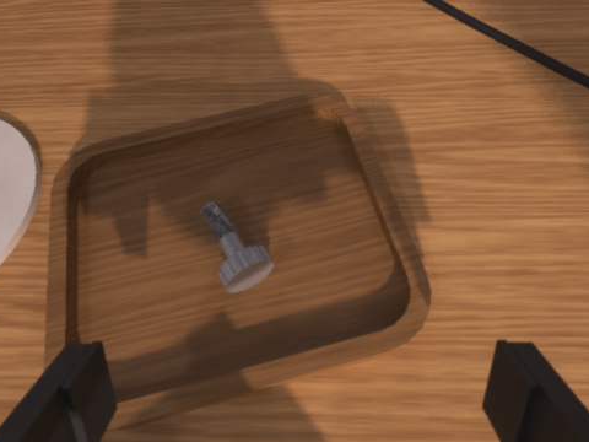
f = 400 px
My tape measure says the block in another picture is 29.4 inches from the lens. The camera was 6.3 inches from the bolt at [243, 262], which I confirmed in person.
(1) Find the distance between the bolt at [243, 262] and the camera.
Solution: 6.3 inches
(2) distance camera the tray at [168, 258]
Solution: 7.4 inches
